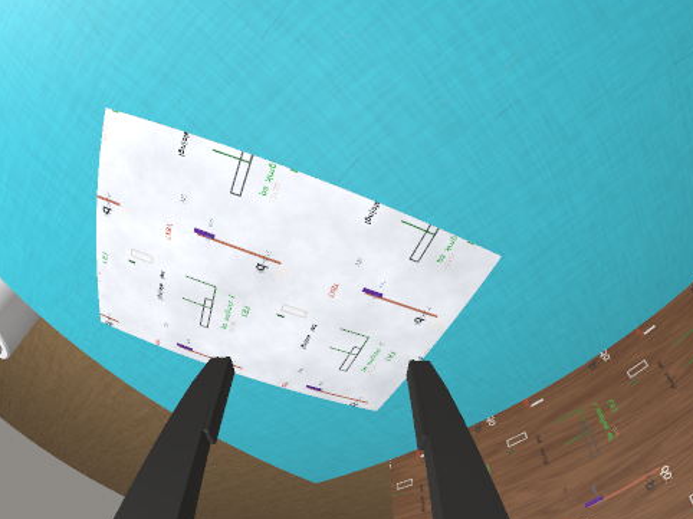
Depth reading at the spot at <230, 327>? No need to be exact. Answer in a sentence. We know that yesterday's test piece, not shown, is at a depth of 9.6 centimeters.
I'd say 29 centimeters.
